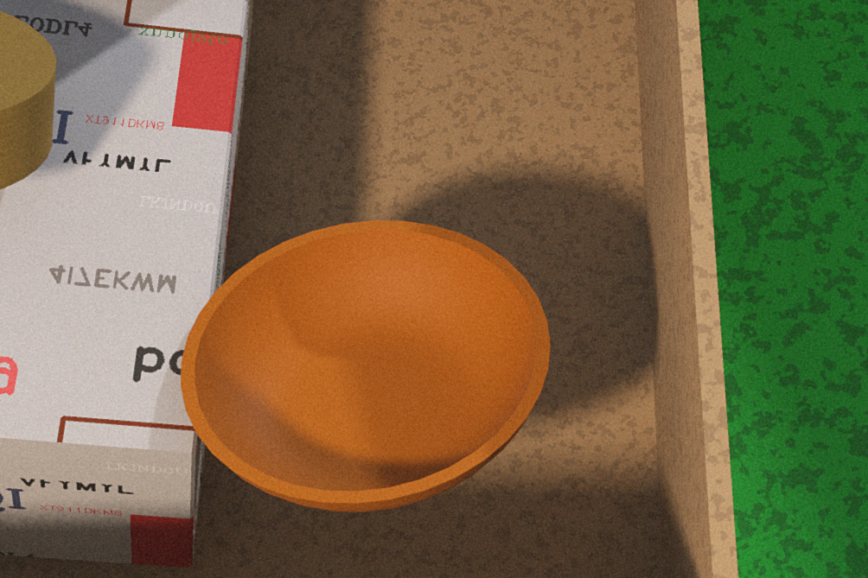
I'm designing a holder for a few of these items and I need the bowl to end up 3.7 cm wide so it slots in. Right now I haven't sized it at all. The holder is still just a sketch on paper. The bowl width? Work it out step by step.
Depth ≈ 40.6 cm
Opposite edges: (182, 389), (550, 343)
Size in pixels = √((550 - 182)² + (389 - 343)²) = 371 px
Focal length ≈ 1900 px
Physical size = depth × size in pixels / focal length = 40.6 × 371 / 1900 = 7.9 cm
